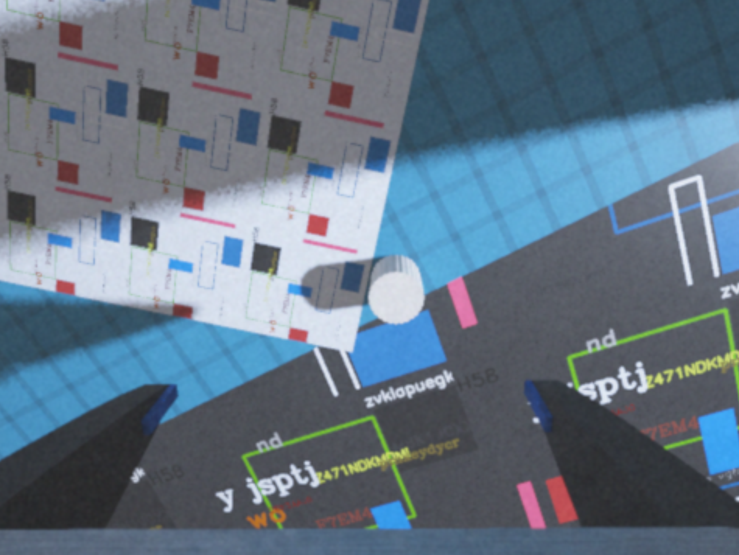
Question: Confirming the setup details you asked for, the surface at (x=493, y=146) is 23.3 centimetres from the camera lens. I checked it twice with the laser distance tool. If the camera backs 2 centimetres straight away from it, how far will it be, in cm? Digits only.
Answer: 25.3

